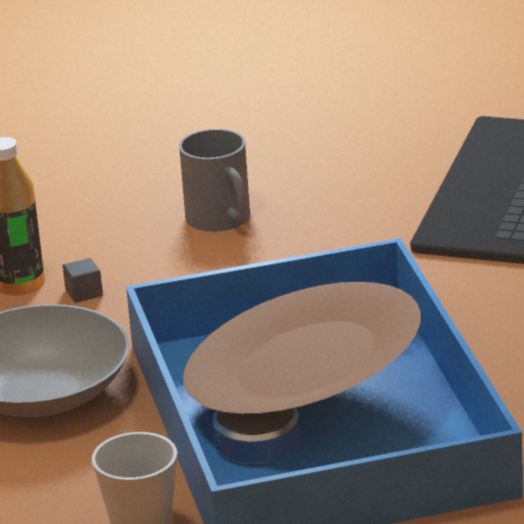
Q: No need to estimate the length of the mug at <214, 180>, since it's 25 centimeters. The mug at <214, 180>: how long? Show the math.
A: Real size ≈ 25.0 cm (from the question)
No estimate is needed, so the answer is 25.0 cm.
